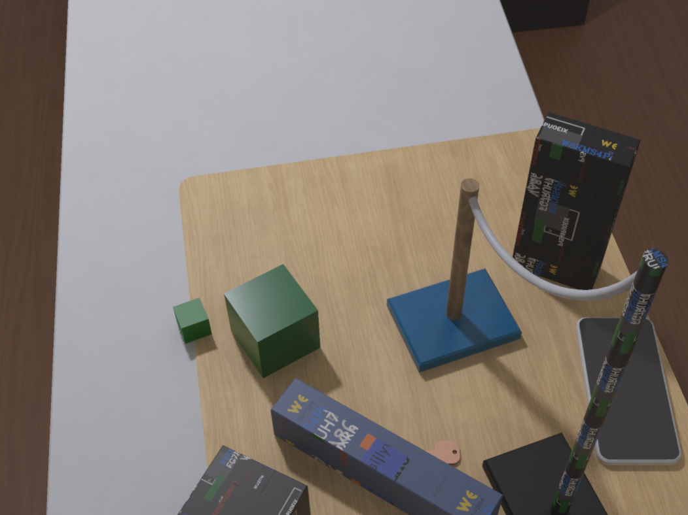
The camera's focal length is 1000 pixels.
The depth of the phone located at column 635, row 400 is 34.5 inches.
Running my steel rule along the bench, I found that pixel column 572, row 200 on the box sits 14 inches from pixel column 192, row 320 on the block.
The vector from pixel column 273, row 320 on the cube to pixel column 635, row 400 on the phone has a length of 12.8 inches.
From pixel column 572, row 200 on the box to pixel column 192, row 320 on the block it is 14 inches.
